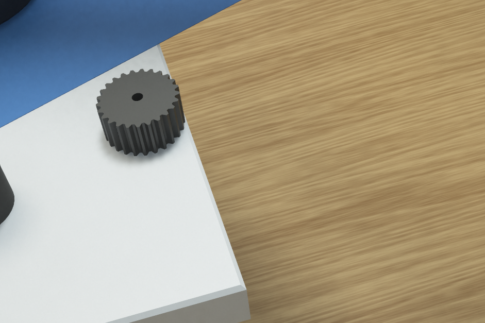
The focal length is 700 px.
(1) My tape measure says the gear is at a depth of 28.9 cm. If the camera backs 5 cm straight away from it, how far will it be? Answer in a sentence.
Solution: That would be 33.9 cm.
